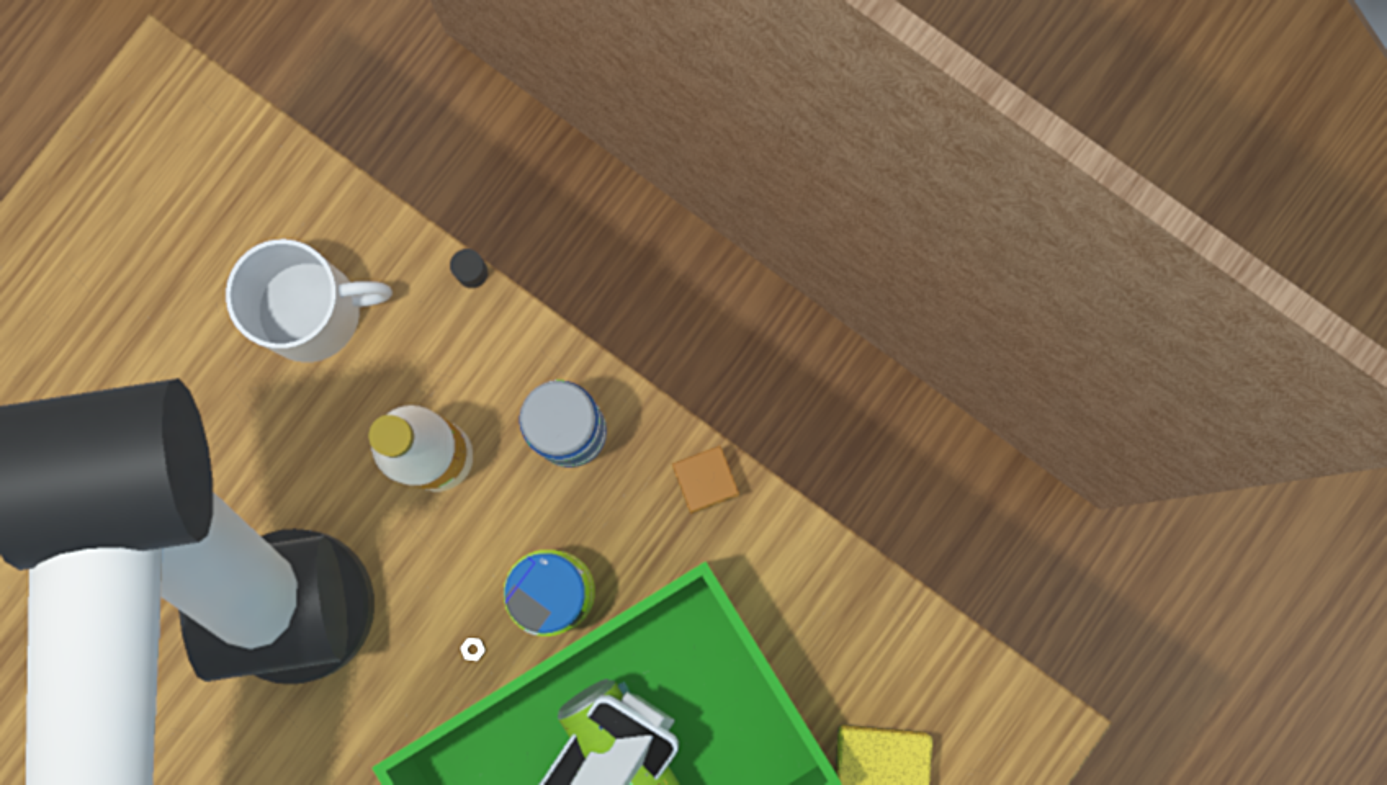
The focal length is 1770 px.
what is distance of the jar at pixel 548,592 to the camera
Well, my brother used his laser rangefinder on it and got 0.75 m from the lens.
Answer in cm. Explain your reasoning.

Depth = 75.0 cm (from the question)
So the depth is 75.0 cm.
